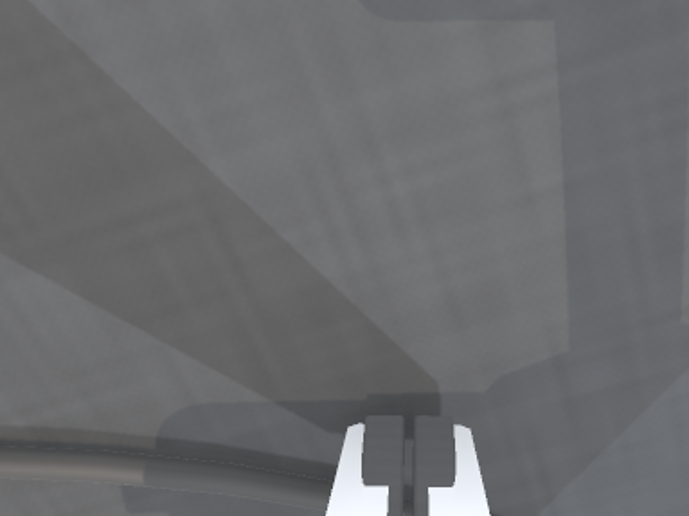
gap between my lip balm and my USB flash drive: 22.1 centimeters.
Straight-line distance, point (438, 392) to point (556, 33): 5.7 centimeters.
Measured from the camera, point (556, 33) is 8.1 centimeters away.
